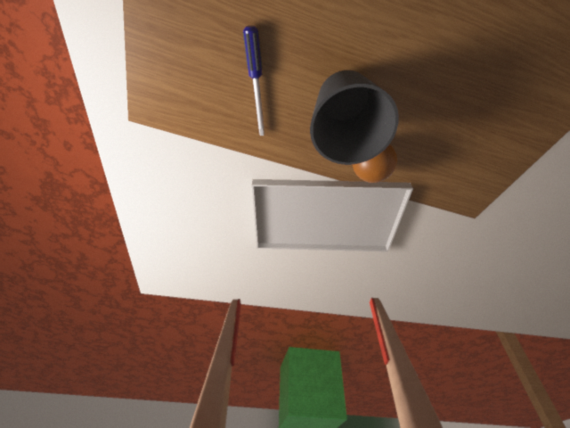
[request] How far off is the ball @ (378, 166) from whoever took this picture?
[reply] 0.37 m.
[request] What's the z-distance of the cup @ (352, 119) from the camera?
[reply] 0.38 m.
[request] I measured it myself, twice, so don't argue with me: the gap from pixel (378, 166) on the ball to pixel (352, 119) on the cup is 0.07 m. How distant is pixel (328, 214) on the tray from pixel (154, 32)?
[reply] 0.34 m.
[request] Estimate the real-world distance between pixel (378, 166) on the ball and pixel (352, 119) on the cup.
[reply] 0.07 m.
